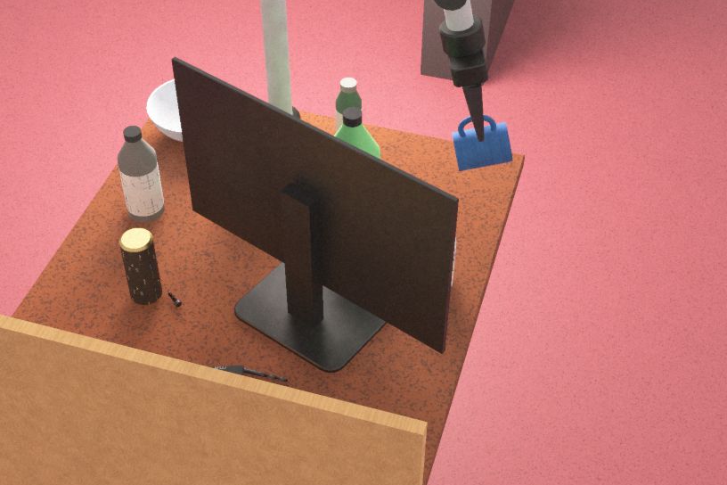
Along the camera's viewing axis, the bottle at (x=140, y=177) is 1.9 m out.
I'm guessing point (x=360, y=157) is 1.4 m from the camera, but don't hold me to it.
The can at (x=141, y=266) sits 1.8 m from the camera.
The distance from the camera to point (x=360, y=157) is 1.5 m.
